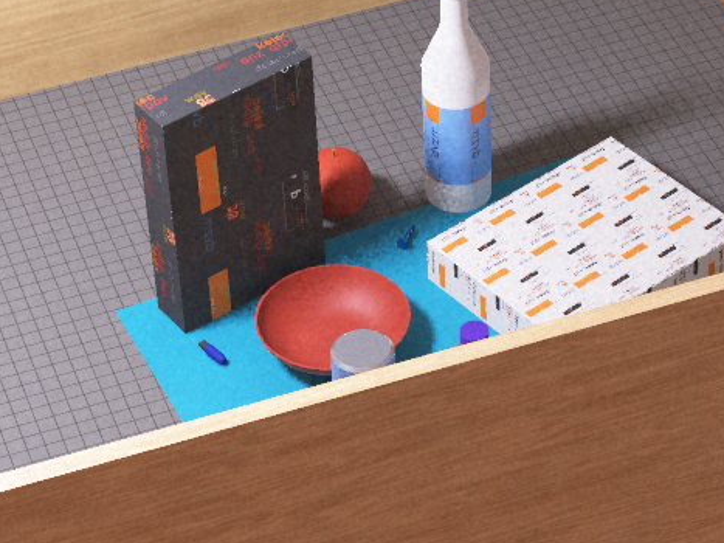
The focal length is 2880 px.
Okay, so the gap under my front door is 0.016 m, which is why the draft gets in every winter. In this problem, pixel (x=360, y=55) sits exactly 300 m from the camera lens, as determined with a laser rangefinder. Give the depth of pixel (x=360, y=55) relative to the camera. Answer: I think there's been a mix-up: it looks like 3.52 m, not 300 m.
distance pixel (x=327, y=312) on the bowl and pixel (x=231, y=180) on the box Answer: roughly 0.2 m
